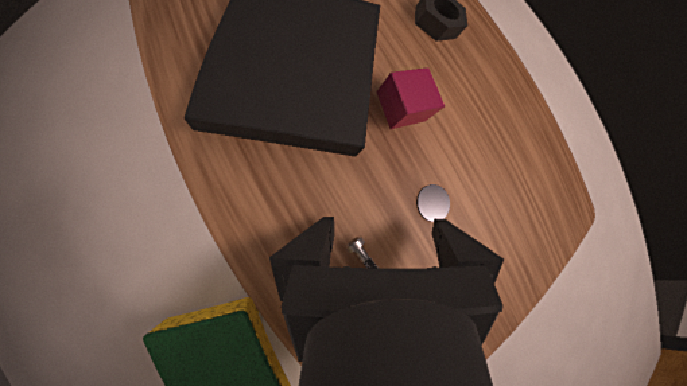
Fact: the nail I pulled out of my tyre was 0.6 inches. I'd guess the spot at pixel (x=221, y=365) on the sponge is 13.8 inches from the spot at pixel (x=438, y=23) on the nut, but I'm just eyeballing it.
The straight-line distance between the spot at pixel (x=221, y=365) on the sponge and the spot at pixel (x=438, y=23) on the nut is 10.1 inches.
